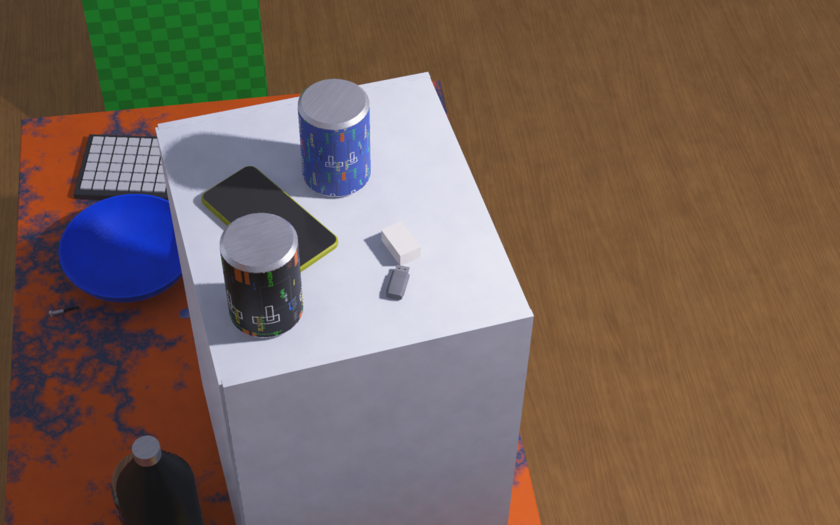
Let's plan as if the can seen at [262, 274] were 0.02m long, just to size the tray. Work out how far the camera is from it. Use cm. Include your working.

Physical size ≈ 12.6 cm
Opposite edges: (255, 213), (268, 337)
Size in the image = √((268 − 255)² + (337 − 213)²) = 125 px
Focal length ≈ 1420 px
Distance = focal length × physical size / size in the image = 1420 × 12.6 / 125 = 143.1 cm
